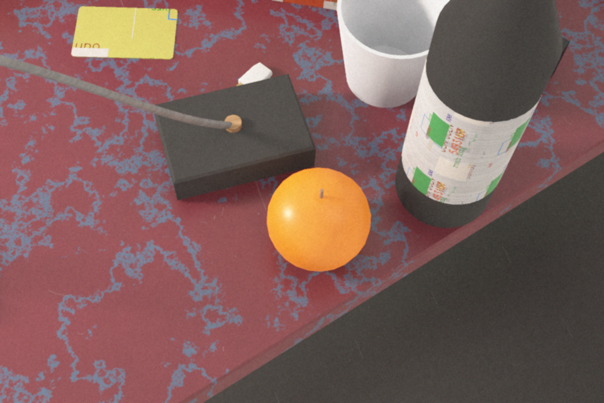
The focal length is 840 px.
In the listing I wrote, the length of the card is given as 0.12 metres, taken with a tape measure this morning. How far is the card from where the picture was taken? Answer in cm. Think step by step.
True size ≈ 12.0 cm (your figure)
Opposite edges: (75, 31), (175, 34)
Apparent size = √((175 − 75)² + (34 − 31)²) = 100 px
Depth = focal length × true size / apparent size = 840 × 12.0 / 100 = 100.8 cm
